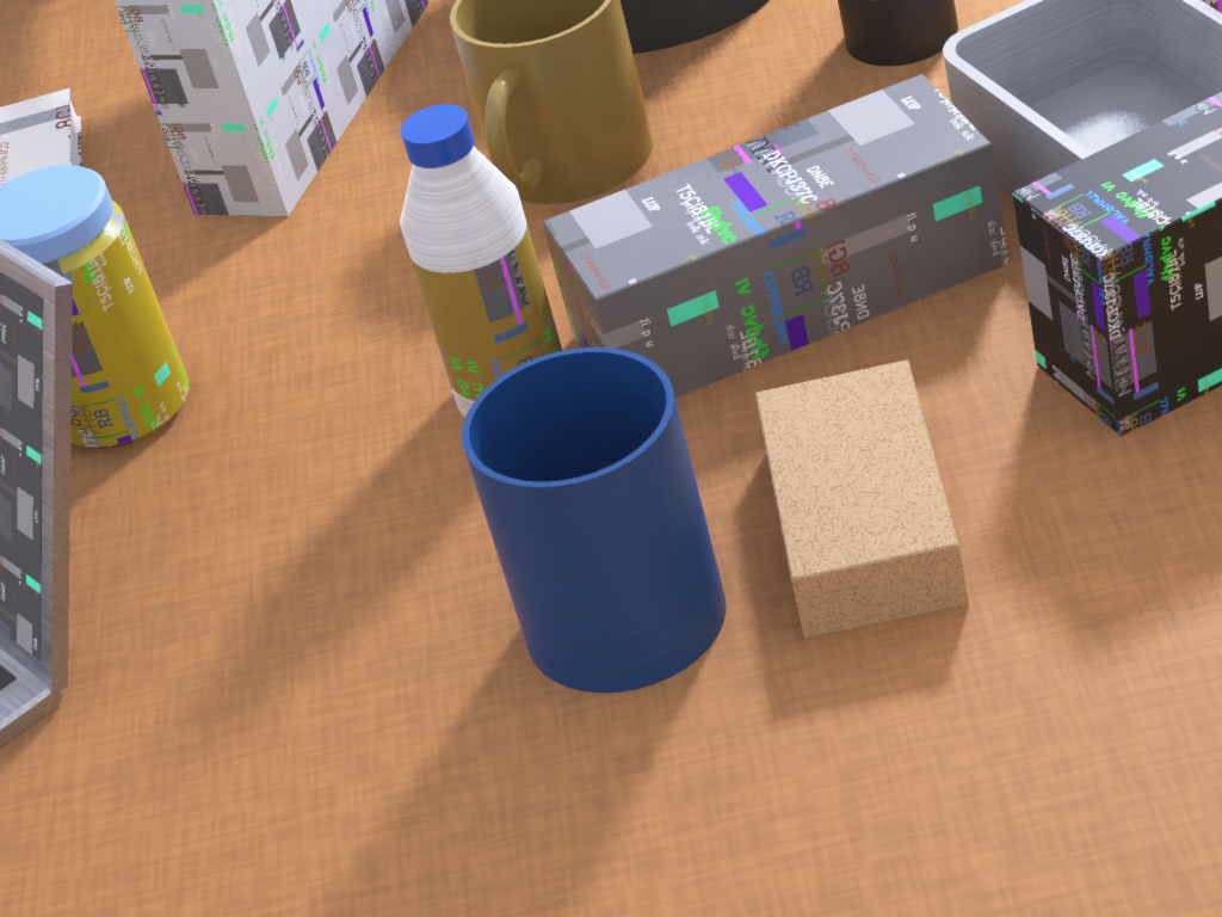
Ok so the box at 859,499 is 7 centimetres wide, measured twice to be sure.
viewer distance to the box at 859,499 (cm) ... 116
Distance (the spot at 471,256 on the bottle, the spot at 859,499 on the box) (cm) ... 22
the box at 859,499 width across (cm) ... 7
